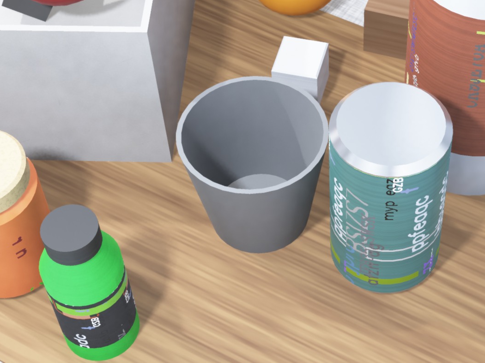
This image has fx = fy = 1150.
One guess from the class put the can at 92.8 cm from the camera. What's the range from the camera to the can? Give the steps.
Actual span ≈ 6.4 cm
Endpoints: (329, 187), (446, 187)
Span in the image = 446 - 329 = 117 px
Distance = focal length × actual span / span in the image = 1150 × 6.4 / 117 = 62.9 cm
